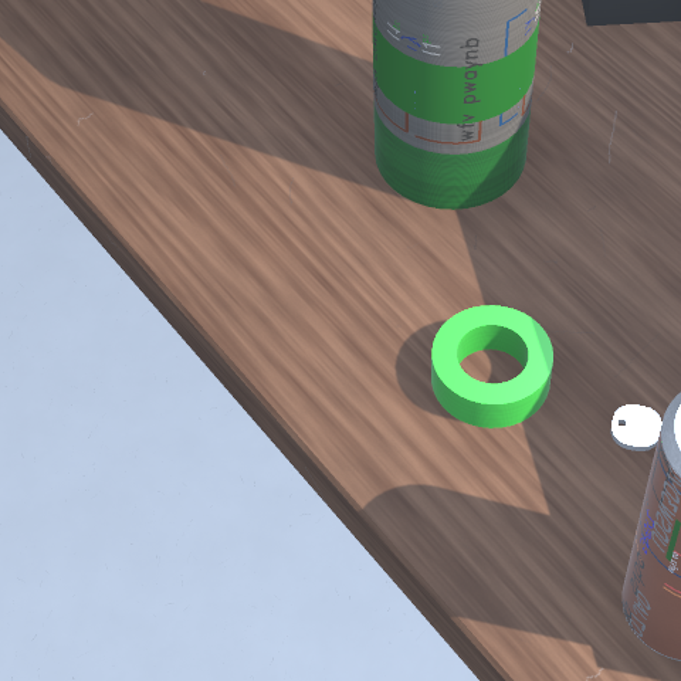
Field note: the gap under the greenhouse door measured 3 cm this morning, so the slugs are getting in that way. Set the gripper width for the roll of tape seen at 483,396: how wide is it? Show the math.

Depth: about 74.1 cm
Edge pixels: (432, 366), (551, 366)
Size in pixels = 551 - 432 = 119 px
Focal length: about 1680 px
Real size = depth * size in pixels / focal length = 74.1 * 119 / 1680 = 5.2 cm
